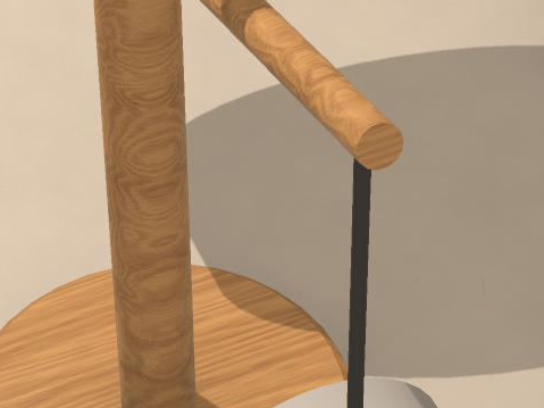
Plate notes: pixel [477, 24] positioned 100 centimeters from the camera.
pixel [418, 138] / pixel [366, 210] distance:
35.7 centimeters
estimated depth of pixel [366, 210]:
60.8 centimeters
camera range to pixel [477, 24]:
100 centimeters
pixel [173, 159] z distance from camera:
77.1 centimeters
